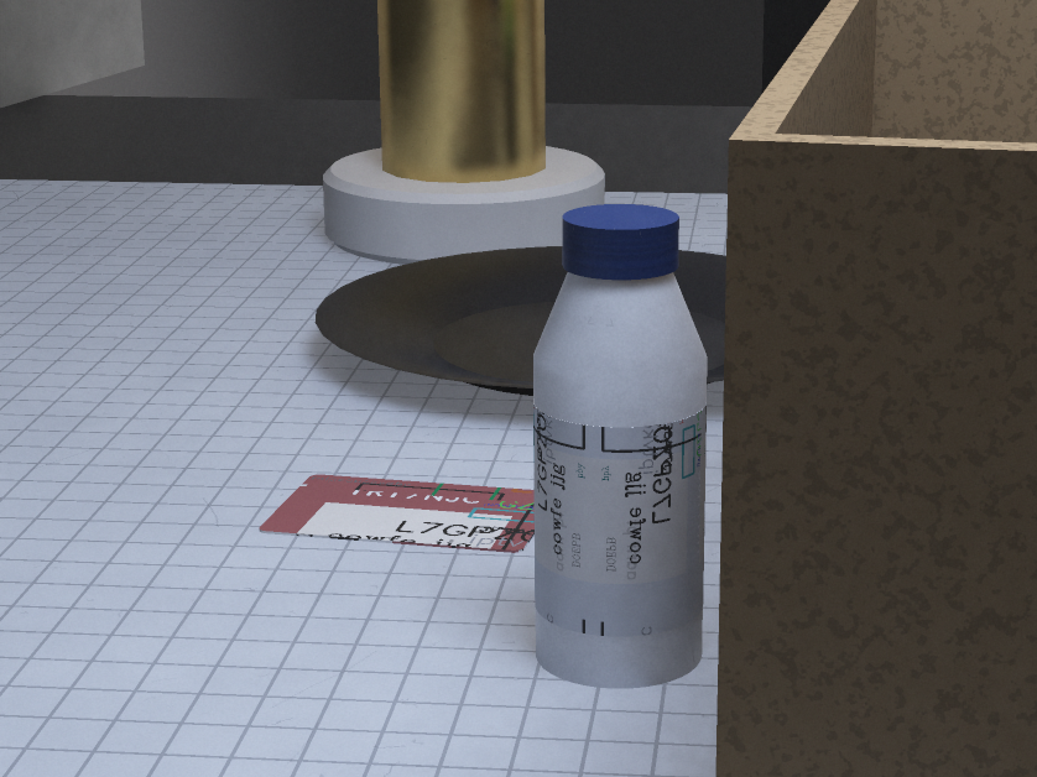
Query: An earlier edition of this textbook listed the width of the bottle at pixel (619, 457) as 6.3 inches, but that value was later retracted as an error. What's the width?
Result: Approximately 1.8 inches.
